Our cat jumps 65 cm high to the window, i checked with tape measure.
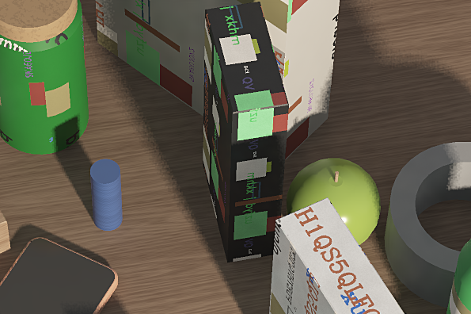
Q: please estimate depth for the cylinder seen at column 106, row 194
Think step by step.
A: Actual size ≈ 2.0 cm
Edges: (92, 195), (120, 194)
Apparent size = √((120 − 92)² + (195 − 194)²) = 28 px
Focal length ≈ 2060 px
Distance = focal length × actual size / apparent size = 2060 × 2.0 / 28 = 147.1 cm
